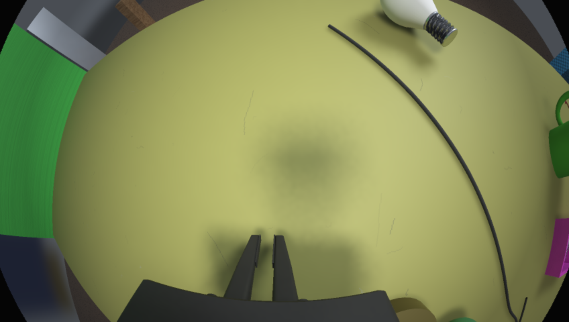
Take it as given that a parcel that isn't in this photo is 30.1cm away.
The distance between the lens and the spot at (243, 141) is 14.5cm.
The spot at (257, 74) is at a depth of 15.7cm.
